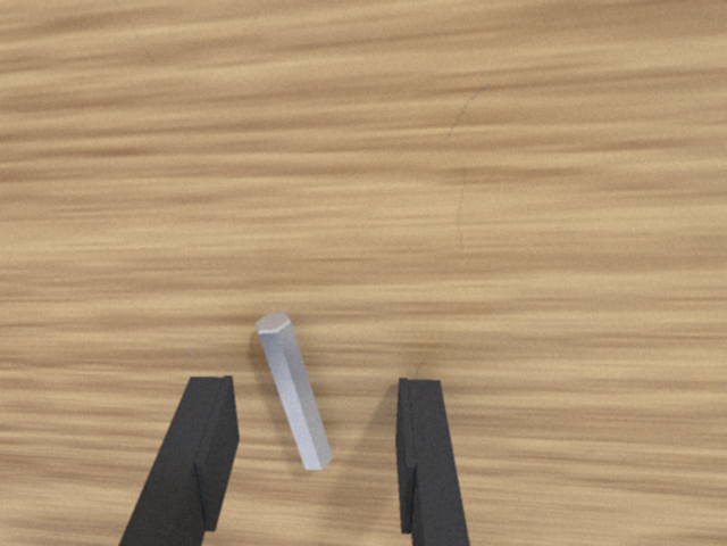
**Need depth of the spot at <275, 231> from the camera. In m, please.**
0.119 metres

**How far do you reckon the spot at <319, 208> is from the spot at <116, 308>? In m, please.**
0.06 metres

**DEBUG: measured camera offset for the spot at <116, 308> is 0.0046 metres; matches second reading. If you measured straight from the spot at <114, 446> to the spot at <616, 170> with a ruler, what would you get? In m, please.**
0.15 metres

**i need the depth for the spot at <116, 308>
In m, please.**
I think there's been a mix-up: it looks like 0.138 metres, not 0.0046 metres.

